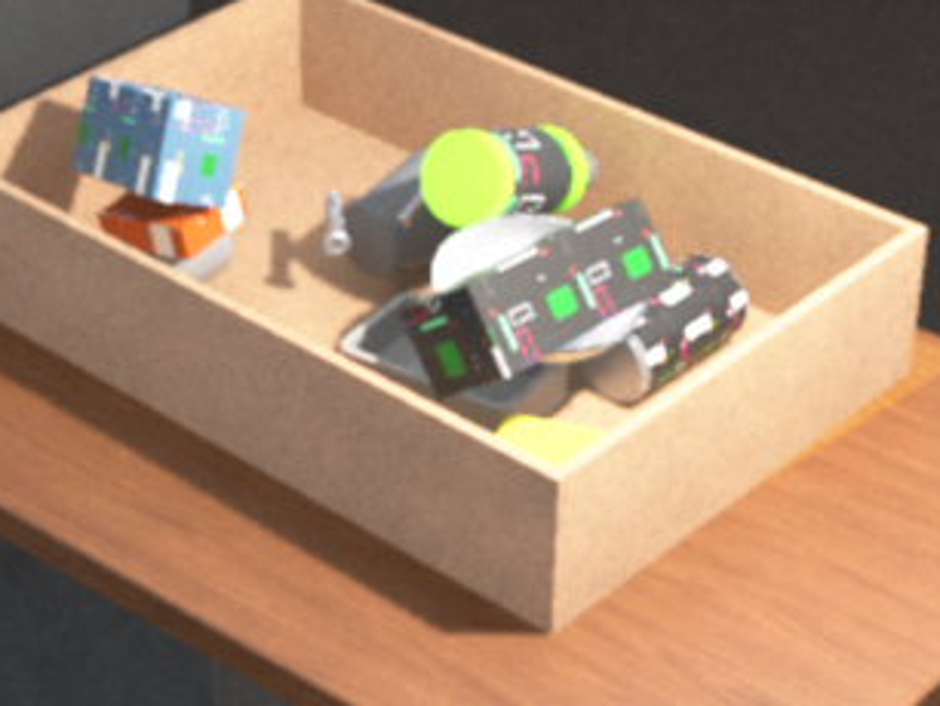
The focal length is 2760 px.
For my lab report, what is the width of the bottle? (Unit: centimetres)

about 6cm

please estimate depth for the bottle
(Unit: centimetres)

about 193cm

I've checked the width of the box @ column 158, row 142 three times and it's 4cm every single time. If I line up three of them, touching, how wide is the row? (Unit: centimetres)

12cm

